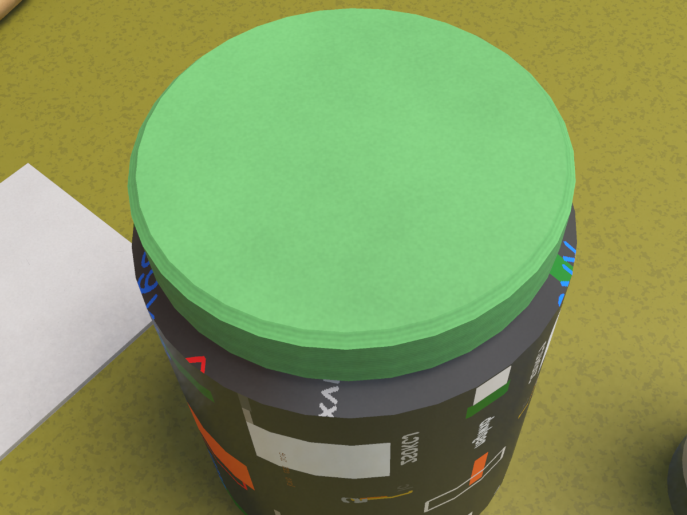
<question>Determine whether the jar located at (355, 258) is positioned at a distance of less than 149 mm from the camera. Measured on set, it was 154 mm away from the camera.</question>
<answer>no</answer>
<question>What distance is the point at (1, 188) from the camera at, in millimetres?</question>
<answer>334 mm</answer>
